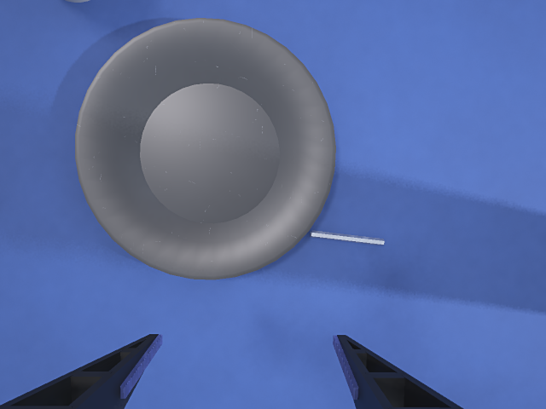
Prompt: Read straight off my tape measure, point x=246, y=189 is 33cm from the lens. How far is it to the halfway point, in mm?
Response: 165 millimetres.

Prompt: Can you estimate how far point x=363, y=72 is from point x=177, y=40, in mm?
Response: 192 millimetres.

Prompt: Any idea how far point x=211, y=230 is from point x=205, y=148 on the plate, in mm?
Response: 87 millimetres.

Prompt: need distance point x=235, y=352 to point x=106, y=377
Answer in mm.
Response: 243 millimetres.

